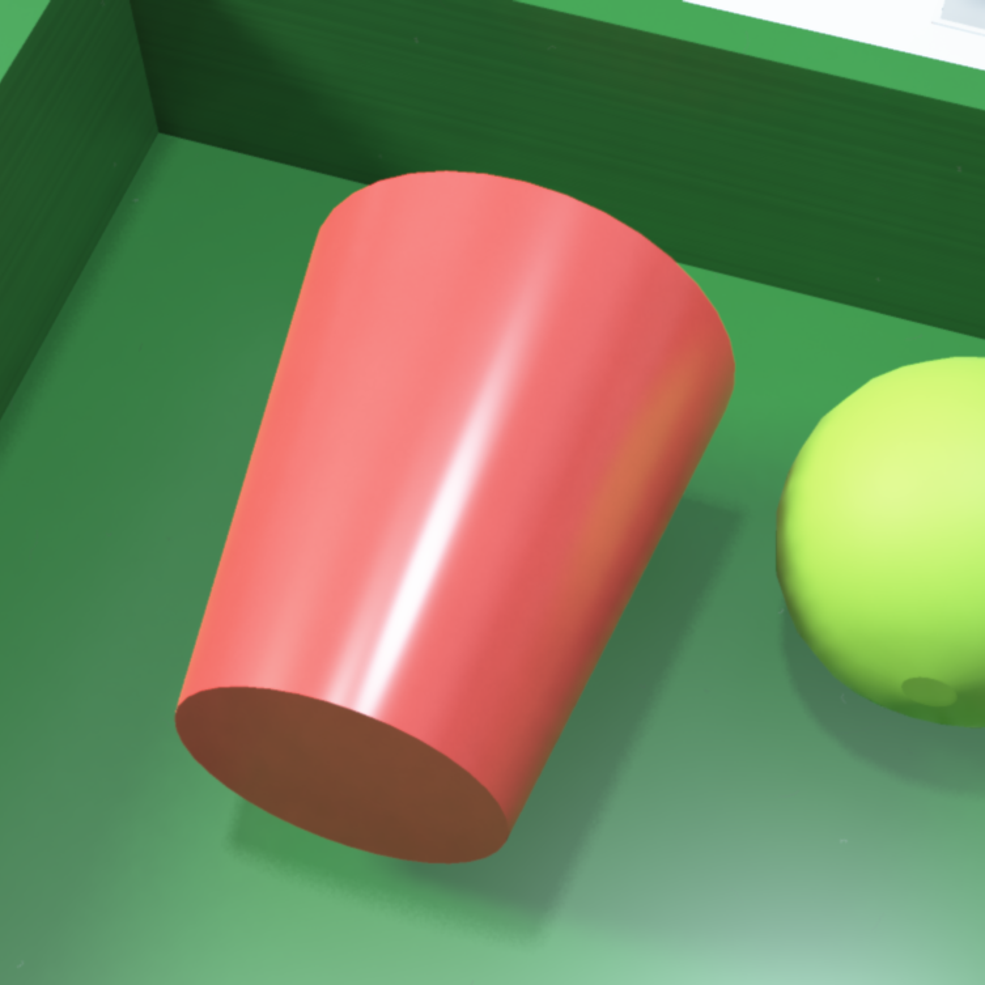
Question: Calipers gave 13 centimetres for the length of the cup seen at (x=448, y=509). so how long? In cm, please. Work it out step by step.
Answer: Physical span = 13.0 cm (from the question)
There's nothing to calculate: the length is 13.0 cm.
